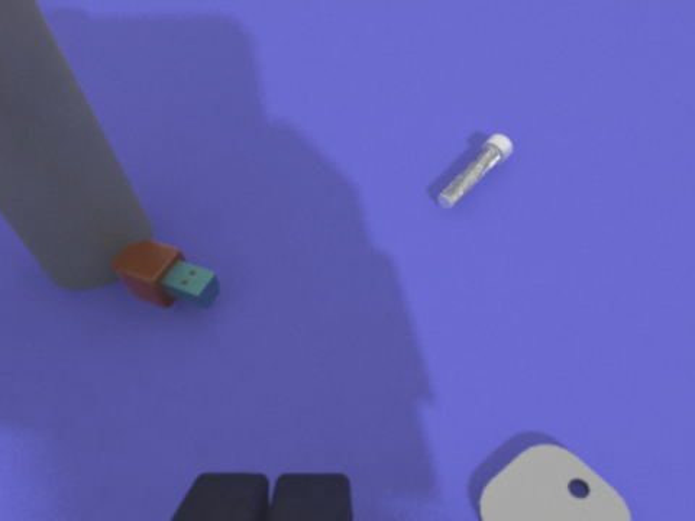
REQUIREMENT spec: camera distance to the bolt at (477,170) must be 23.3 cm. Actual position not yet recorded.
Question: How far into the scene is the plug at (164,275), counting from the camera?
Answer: 16.3 cm

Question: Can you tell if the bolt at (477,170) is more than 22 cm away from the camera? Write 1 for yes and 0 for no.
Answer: 0

